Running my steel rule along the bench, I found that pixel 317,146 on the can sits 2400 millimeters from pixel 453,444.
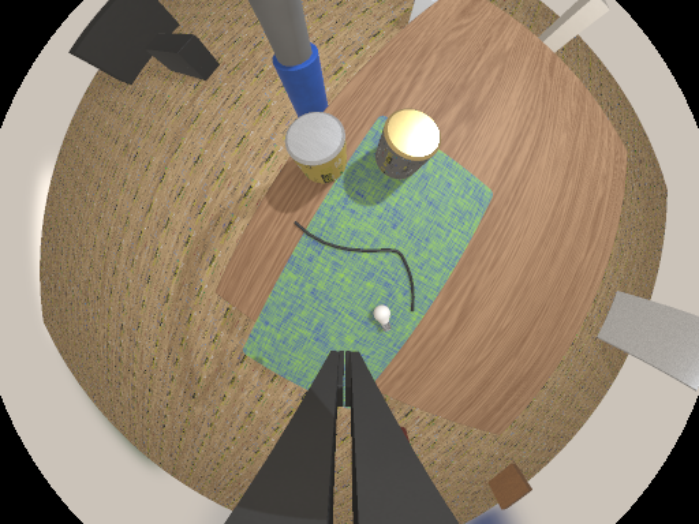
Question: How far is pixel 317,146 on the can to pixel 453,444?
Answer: 2400 millimeters.

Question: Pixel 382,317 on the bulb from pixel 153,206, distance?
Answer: 1824 millimeters.

